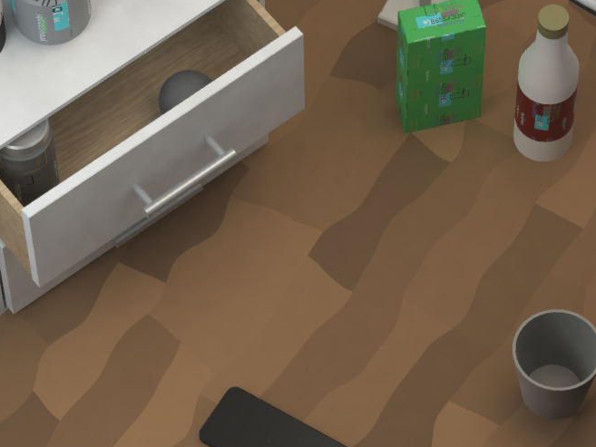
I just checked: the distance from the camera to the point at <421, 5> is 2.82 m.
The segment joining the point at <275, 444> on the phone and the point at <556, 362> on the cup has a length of 0.21 m.
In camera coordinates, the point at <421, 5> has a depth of 2.82 m.
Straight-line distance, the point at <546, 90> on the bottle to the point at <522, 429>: 0.25 m.
